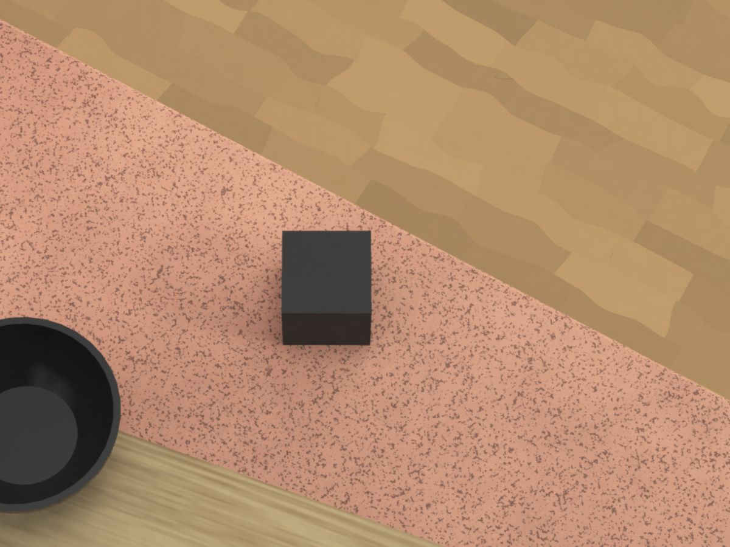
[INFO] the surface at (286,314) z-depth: 105.2 cm.
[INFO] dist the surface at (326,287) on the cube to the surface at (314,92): 105 cm.
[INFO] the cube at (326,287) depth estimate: 105.5 cm.
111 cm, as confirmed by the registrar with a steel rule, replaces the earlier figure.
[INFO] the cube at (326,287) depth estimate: 111 cm.
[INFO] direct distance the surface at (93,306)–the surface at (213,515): 11.4 cm.
